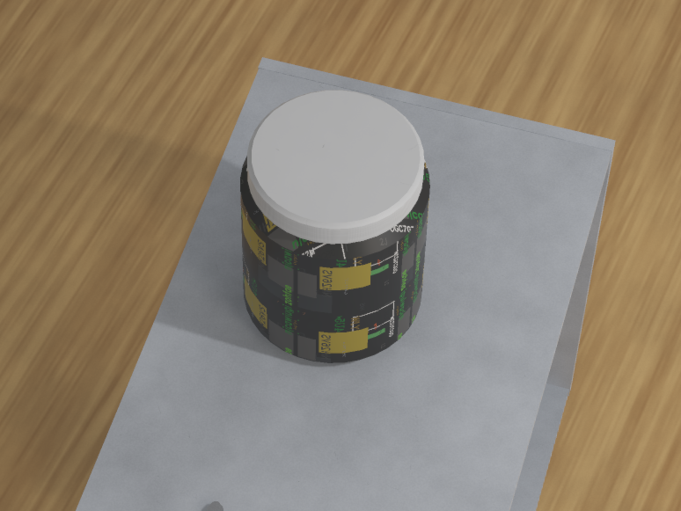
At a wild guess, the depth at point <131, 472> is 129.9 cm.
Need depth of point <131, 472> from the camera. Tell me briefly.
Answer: Somewhere near 106 cm.
